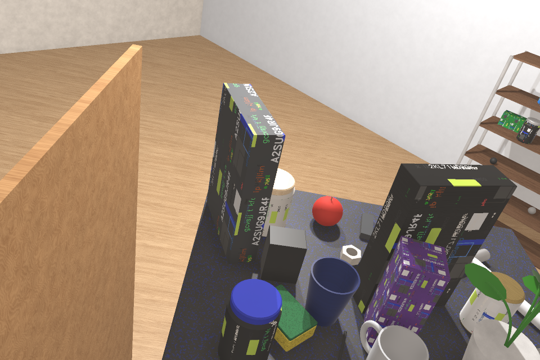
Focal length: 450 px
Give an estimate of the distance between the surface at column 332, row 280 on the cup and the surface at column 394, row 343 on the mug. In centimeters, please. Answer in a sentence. The distance is about 14.9 centimetres.
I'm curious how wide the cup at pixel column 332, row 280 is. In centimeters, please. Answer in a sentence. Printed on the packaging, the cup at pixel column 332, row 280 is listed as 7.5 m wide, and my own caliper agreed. I think there's been a mix-up: it looks like 7.5 centimetres, not 7.5 m.
